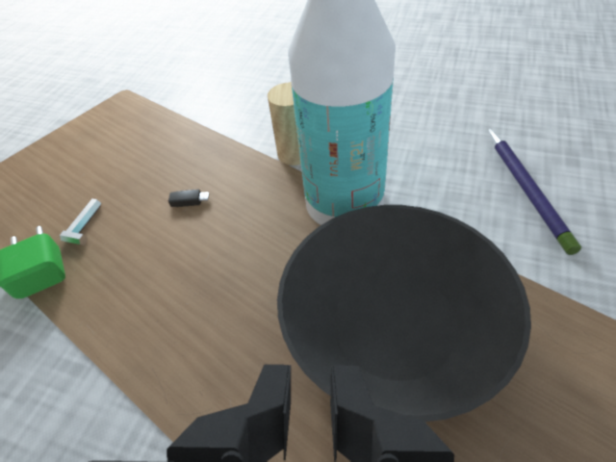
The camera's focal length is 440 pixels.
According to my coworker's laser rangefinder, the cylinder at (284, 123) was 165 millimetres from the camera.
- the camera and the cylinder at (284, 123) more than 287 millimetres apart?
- no
